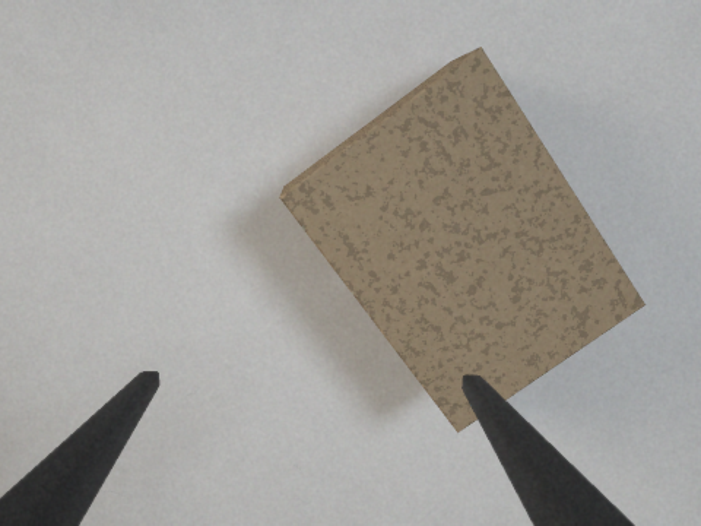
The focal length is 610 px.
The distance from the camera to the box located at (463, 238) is 21 centimetres.
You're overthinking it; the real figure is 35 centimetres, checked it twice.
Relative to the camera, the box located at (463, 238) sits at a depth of 35 centimetres.
